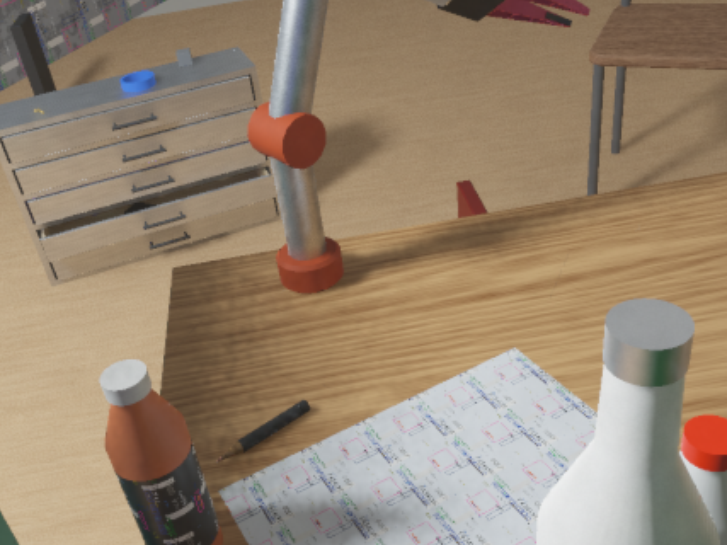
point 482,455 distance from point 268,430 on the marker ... 180mm
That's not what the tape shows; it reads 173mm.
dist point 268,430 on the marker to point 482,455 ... 173mm
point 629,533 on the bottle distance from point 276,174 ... 538mm
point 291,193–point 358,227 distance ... 1560mm
